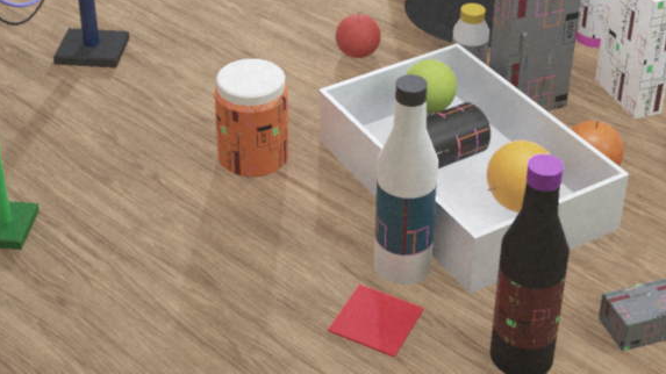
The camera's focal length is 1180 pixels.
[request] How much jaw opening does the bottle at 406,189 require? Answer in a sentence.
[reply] For the bottle at 406,189, the width is 5.8 cm.
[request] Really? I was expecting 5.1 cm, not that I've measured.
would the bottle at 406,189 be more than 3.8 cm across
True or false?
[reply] True
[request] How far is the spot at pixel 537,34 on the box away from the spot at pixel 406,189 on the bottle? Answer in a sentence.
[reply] The vector from the spot at pixel 537,34 on the box to the spot at pixel 406,189 on the bottle has a length of 34.4 cm.
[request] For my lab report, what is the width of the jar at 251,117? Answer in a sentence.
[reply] Width-wise, the jar at 251,117 comes in at 8.1 cm.
